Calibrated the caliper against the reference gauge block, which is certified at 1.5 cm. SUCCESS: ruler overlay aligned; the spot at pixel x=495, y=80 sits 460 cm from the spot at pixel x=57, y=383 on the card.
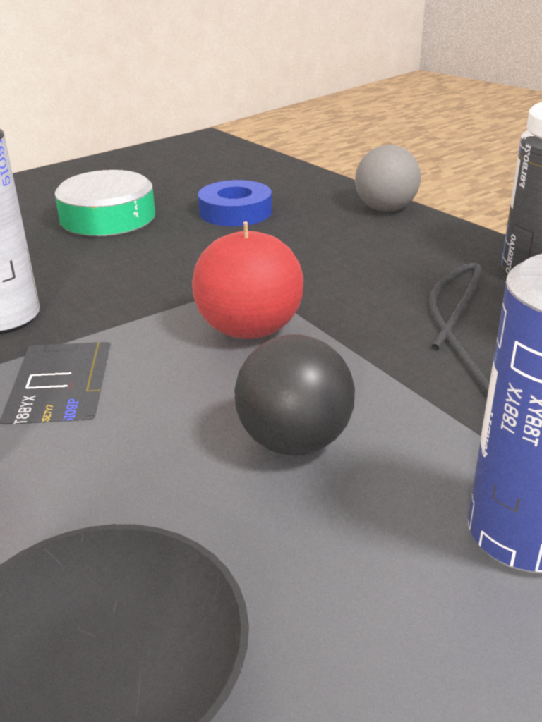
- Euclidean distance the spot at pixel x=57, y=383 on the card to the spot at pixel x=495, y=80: 460 cm
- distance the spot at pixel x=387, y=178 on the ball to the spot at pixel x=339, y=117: 338.9 cm
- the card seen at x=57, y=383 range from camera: 57.1 cm
